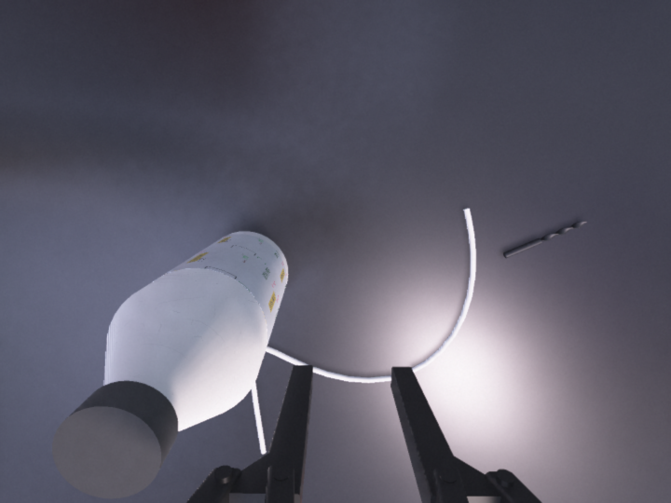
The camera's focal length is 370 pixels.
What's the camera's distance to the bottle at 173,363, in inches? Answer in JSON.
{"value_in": 5}
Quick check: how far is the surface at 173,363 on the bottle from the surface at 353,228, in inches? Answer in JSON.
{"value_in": 7.5}
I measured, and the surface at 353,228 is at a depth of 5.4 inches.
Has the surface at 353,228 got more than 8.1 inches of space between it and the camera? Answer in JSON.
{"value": false}
